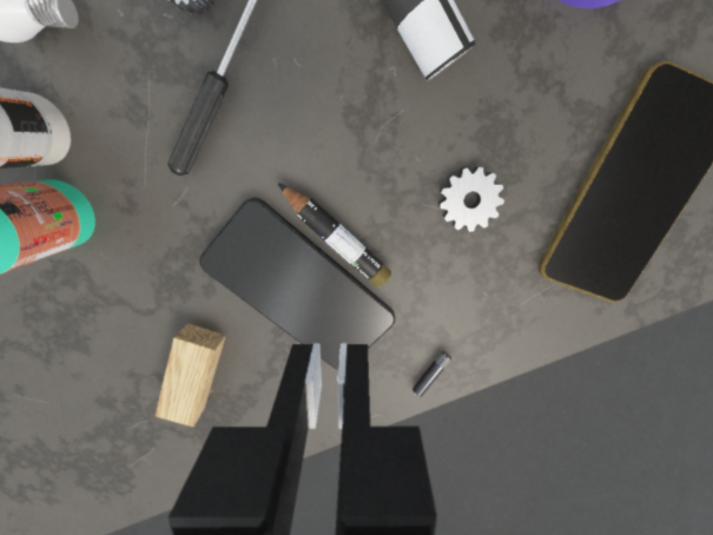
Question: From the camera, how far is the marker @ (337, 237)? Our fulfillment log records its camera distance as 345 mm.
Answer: 345 mm

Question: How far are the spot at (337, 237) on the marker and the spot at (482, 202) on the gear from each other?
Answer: 145 mm

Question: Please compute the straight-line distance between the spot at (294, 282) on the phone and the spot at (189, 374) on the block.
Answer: 152 mm

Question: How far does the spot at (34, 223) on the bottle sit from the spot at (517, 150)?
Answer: 428 mm

